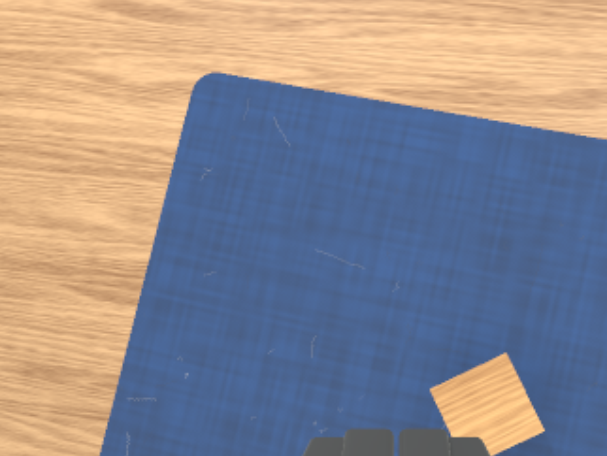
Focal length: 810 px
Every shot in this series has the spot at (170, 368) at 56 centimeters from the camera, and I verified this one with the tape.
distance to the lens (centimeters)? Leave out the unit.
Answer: 56
